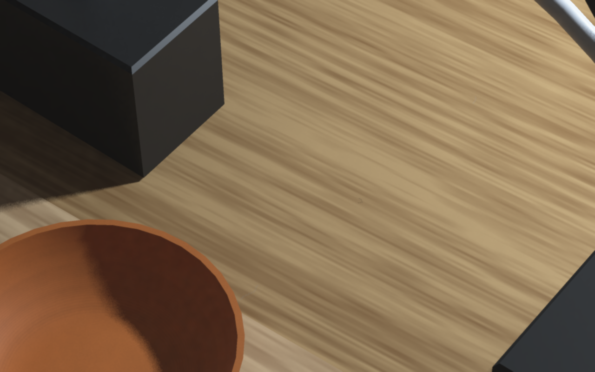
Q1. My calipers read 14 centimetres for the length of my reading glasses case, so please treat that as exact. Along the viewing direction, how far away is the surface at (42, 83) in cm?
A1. 93.3 centimetres

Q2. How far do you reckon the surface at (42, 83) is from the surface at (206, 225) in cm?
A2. 10.4 centimetres

